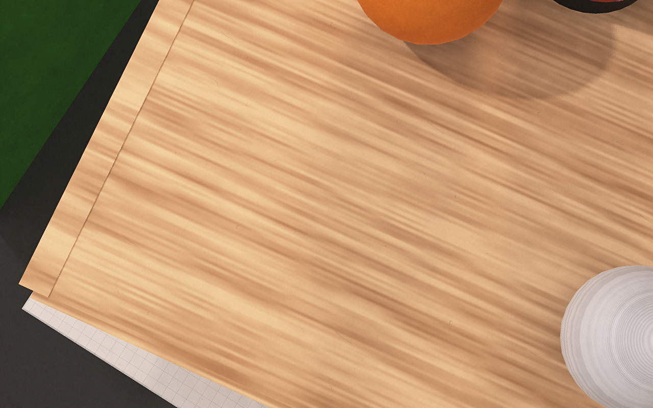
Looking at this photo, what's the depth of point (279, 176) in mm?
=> 395
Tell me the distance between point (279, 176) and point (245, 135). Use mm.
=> 25
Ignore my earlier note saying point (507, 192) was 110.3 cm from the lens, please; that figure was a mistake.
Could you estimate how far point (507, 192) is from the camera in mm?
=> 395
